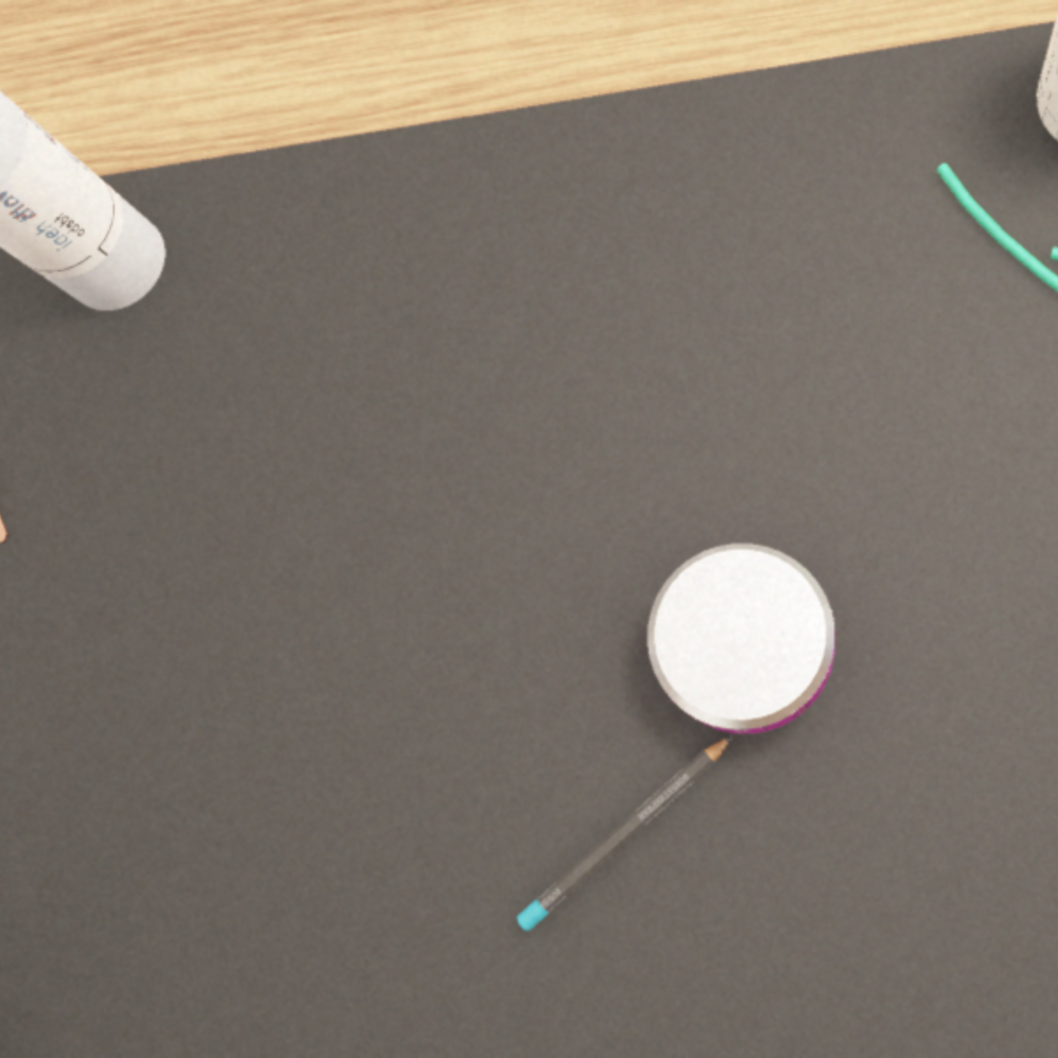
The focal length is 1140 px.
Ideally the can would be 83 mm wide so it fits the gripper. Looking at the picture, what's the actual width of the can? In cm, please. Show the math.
Depth ≈ 51.5 cm
Opposite edges: (648, 638), (833, 638)
Size in the image = 833 − 648 = 185 px
Physical size = depth × size in the image ÷ focal length = 51.5 × 185 ÷ 1140 = 8.4 cm
